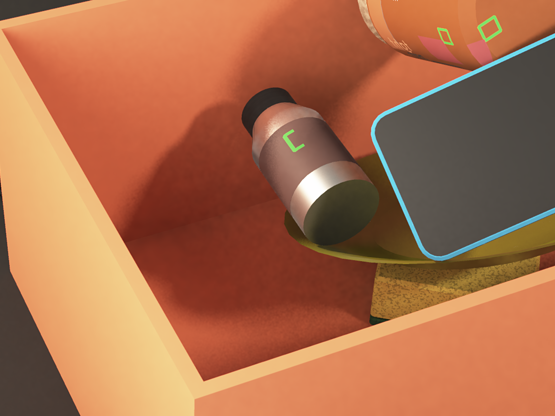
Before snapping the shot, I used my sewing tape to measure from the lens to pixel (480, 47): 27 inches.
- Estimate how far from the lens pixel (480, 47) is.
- 27 inches
